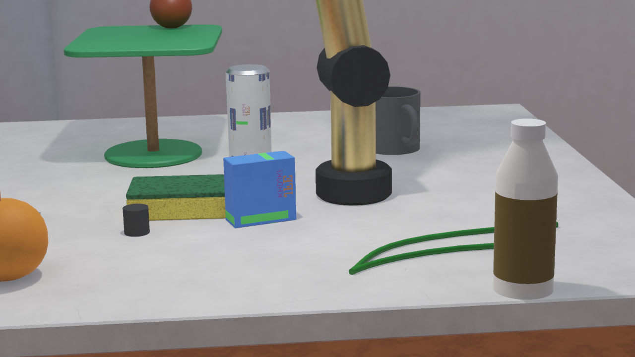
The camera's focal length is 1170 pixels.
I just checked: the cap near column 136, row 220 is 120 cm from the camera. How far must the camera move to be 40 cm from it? 80 cm
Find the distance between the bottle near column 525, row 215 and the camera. 100 cm
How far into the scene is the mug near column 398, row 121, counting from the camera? 149.3 cm
